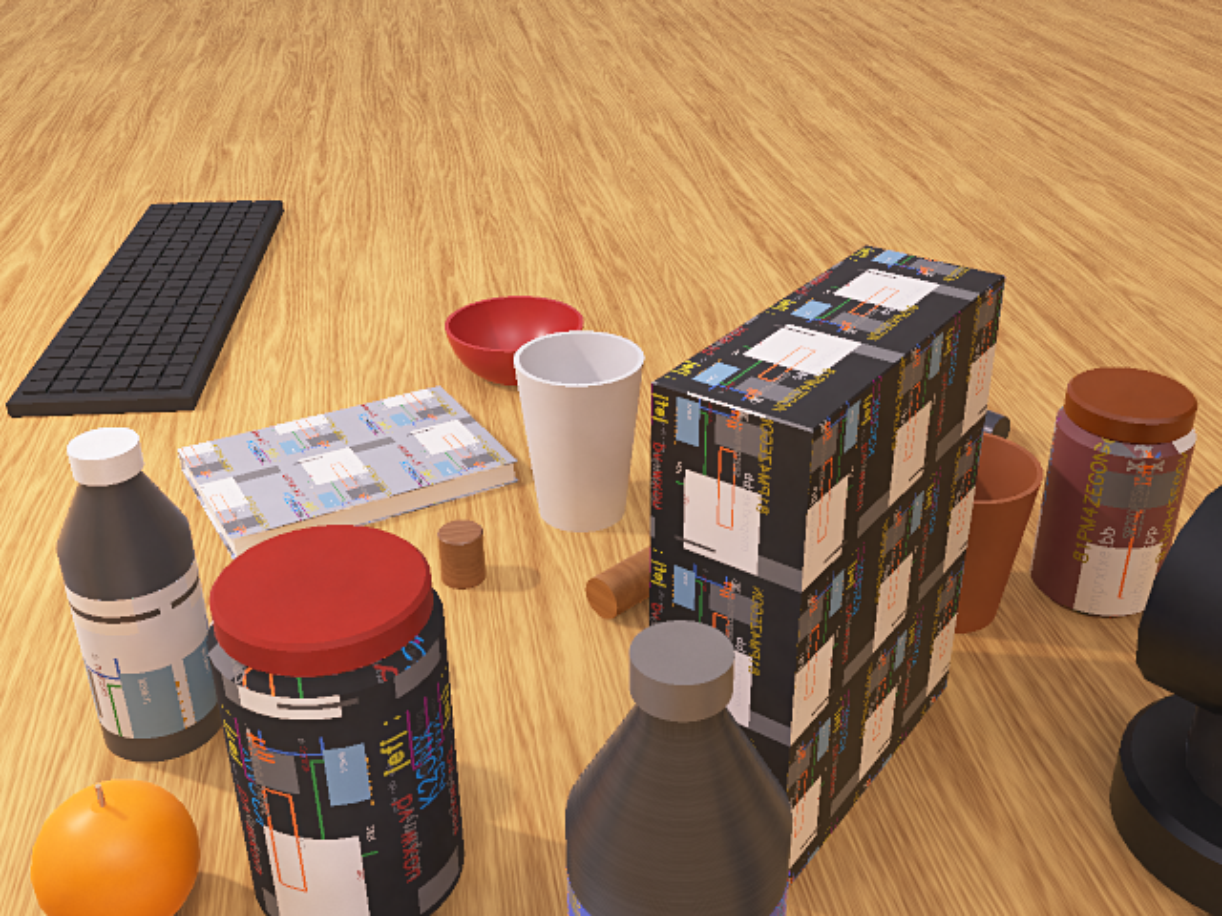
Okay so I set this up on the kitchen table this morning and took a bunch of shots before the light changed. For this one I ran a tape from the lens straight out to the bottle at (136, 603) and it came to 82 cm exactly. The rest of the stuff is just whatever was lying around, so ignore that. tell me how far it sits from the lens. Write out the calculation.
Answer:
Depth ≈ 82.0 cm, as given
Answer: 82.0 cm
